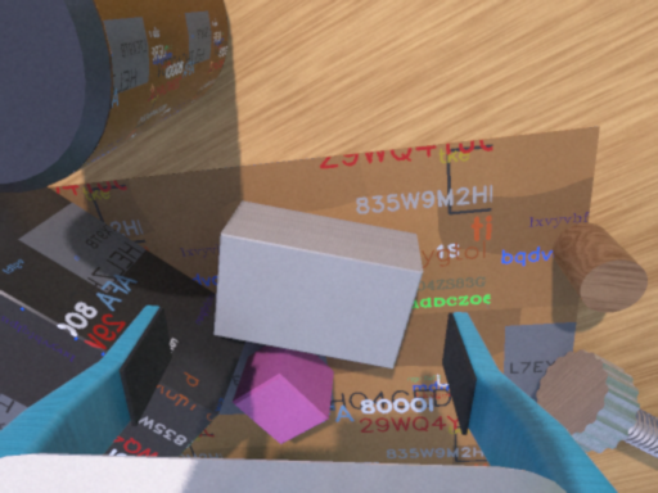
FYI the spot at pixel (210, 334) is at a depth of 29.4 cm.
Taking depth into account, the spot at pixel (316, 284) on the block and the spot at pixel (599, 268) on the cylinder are 14.6 cm apart.
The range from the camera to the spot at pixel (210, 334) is 29.4 cm.
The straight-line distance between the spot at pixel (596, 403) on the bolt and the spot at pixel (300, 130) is 23.5 cm.
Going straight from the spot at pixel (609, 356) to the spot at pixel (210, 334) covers 26.7 cm.
